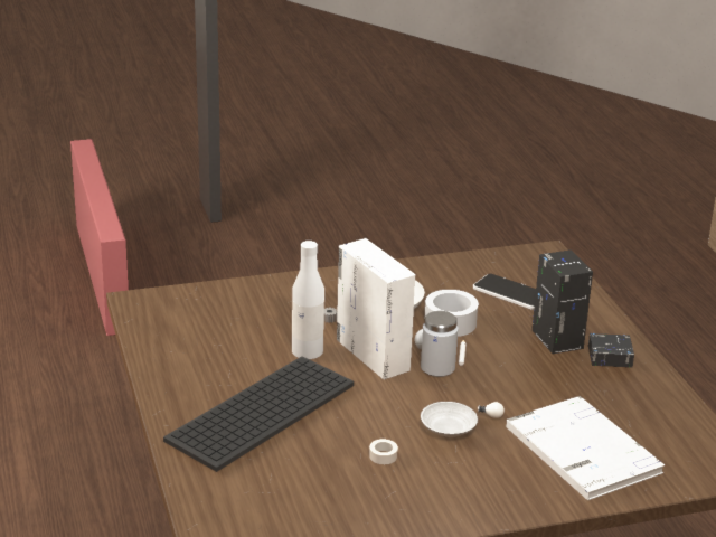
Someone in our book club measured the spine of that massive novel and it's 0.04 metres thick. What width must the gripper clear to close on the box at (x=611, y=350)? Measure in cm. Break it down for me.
Depth ≈ 274.4 cm
Endpoints: (588, 349), (633, 351)
Apparent span = √((633 - 588)² + (351 - 349)²) = 45 px
Focal length ≈ 1440 px
Actual span = depth · apparent span / focal length = 274.4 · 45 / 1440 = 8.6 cm
